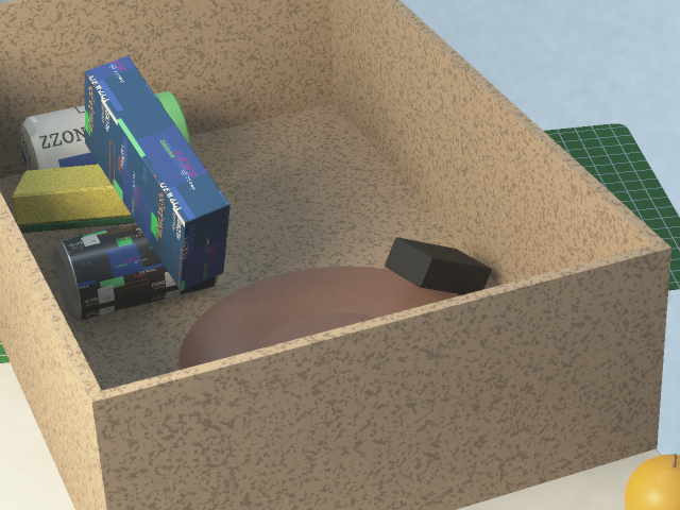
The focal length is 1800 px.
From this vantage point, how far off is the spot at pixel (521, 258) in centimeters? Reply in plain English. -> Close to 141.9 cm.
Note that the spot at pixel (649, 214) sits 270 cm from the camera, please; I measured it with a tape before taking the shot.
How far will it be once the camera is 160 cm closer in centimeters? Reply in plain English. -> It works out to 110 cm.
